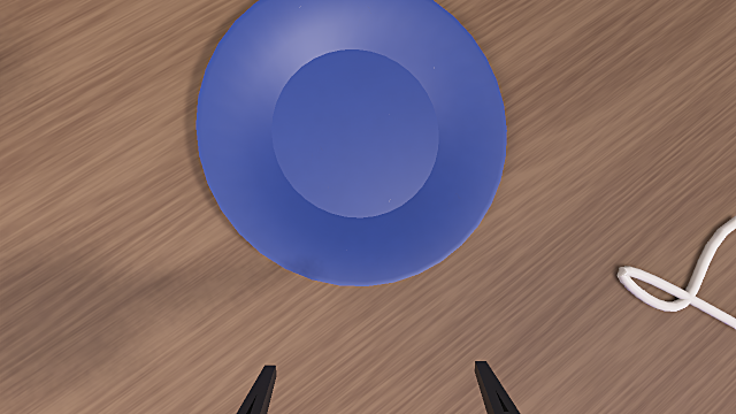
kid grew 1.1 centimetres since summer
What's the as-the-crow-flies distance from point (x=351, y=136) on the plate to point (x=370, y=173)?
2.6 centimetres

